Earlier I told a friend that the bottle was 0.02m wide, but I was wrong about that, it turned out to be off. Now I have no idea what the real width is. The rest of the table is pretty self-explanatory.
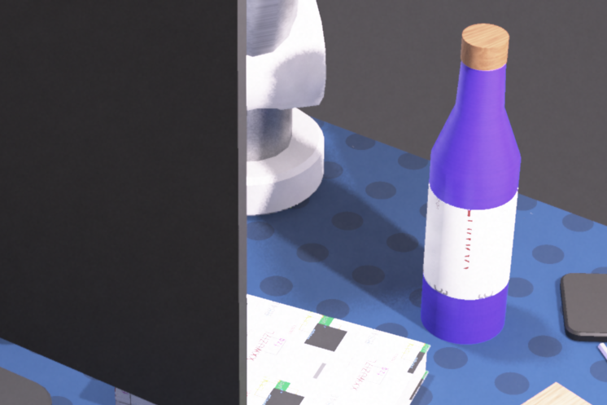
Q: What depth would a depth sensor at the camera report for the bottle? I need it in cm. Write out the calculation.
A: True size ≈ 5.8 cm
Opposite edges: (430, 180), (517, 188)
Apparent size = √((517 - 430)² + (188 - 180)²) = 87 px
Focal length ≈ 2050 px
Depth = focal length × true size / apparent size = 2050 × 5.8 / 87 = 136.7 cm
